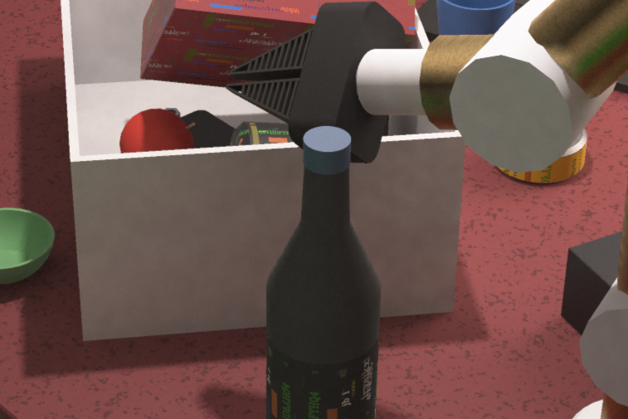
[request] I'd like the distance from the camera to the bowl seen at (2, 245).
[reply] around 154.2 centimetres
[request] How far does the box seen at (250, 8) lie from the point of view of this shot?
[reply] around 147.2 centimetres
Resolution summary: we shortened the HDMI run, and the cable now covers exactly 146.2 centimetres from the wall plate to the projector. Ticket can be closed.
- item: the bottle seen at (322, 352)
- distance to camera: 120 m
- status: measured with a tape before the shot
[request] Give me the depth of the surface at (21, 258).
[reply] around 153.2 centimetres
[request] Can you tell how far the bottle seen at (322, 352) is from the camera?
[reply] Roughly 118.9 centimetres. The 120 m figure must have the wrong number or unit.
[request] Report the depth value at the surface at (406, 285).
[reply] around 146.4 centimetres
